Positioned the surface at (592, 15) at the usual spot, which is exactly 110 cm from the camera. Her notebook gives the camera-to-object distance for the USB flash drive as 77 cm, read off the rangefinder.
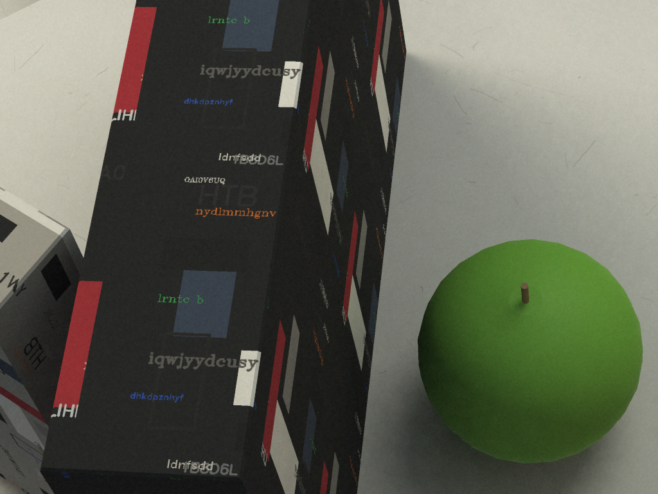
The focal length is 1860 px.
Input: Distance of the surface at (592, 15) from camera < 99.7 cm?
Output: No.
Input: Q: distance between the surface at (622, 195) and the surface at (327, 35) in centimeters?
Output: It comes to 26.9 cm.
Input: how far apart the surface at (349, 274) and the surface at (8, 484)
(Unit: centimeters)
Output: I get 22.7 cm.
